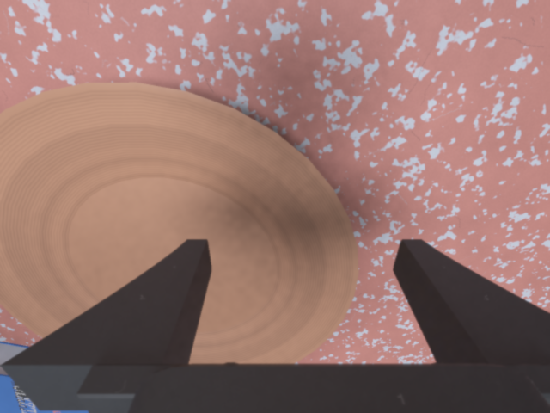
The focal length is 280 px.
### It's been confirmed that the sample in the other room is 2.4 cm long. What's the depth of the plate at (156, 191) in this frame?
16.5 cm

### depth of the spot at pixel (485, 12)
12.2 cm

